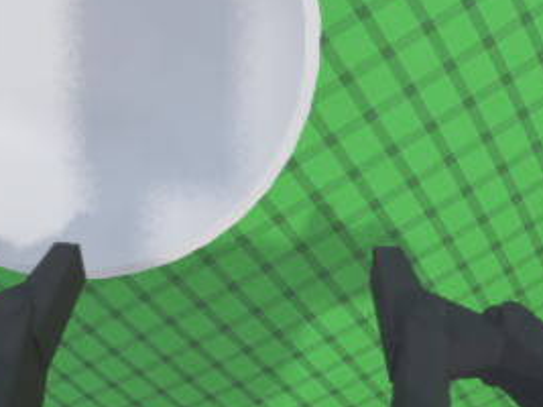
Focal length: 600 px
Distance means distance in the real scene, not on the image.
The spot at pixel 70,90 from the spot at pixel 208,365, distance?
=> approximately 11.1 cm
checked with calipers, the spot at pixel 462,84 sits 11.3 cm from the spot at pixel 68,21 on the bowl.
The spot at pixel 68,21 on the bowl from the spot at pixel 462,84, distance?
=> 11.3 cm
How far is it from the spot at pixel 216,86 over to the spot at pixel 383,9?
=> approximately 5 cm
